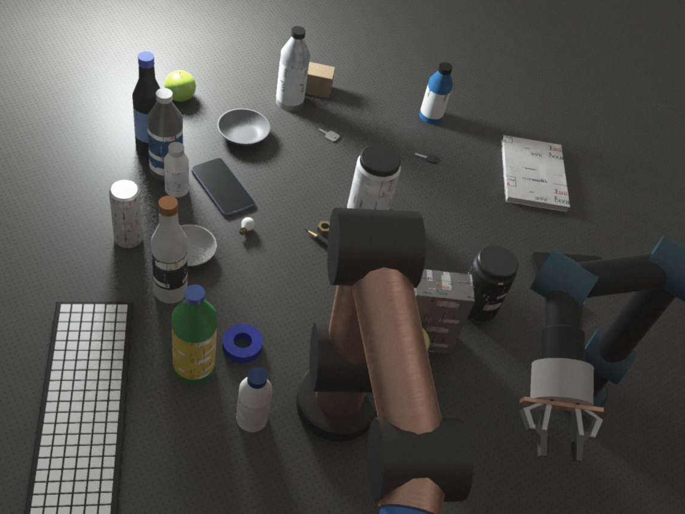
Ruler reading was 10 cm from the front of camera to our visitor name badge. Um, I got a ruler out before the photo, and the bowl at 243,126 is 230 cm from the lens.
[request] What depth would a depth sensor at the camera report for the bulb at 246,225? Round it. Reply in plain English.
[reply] The depth is 203 cm.
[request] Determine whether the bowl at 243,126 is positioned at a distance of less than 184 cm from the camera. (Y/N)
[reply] N
